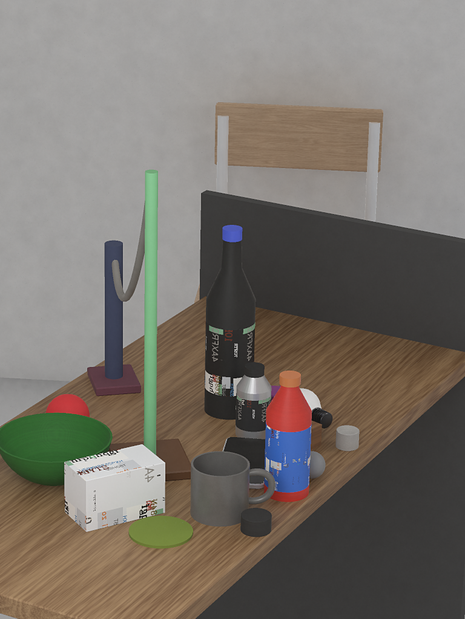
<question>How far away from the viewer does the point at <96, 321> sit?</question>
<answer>approx. 5.43 metres</answer>
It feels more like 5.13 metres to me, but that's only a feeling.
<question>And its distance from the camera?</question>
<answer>approx. 5.43 metres</answer>
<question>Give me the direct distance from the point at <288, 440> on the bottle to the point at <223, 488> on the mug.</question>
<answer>approx. 0.12 metres</answer>
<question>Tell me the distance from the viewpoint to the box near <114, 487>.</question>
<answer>approx. 2.74 metres</answer>
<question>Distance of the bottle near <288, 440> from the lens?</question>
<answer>approx. 2.81 metres</answer>
